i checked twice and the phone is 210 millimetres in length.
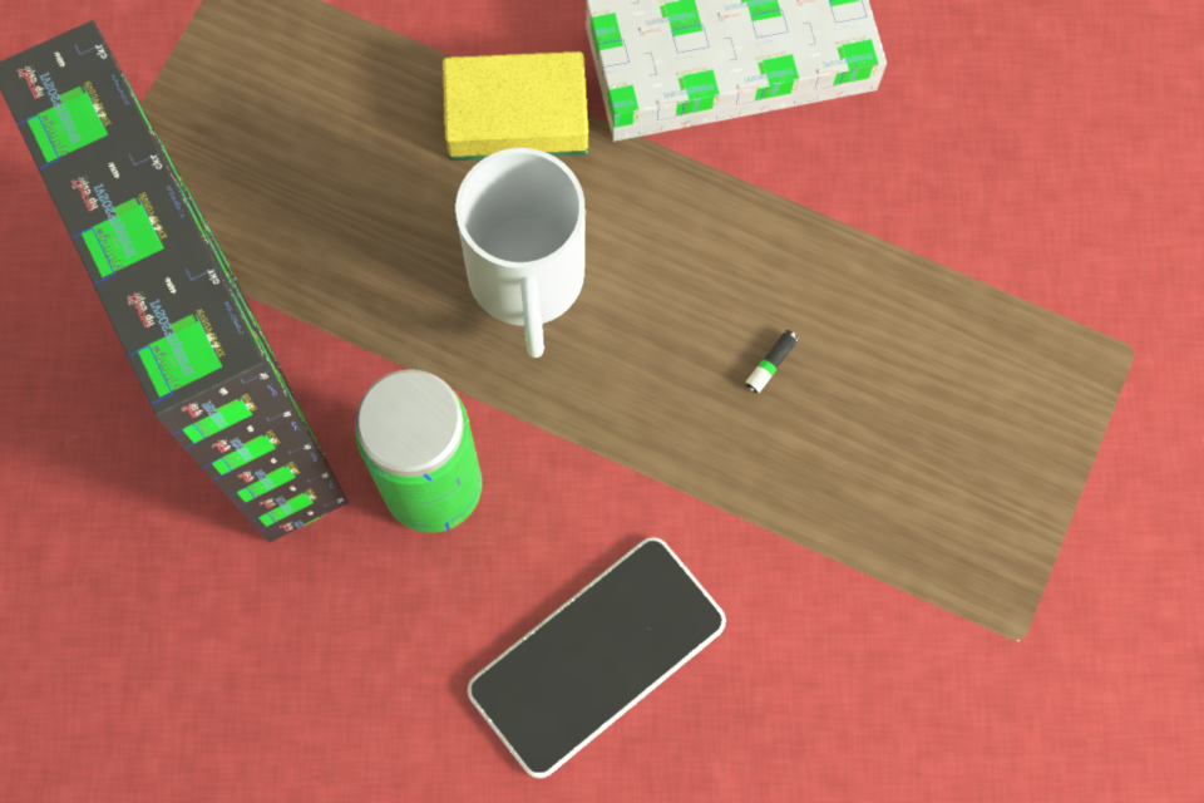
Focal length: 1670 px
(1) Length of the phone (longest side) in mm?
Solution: 210
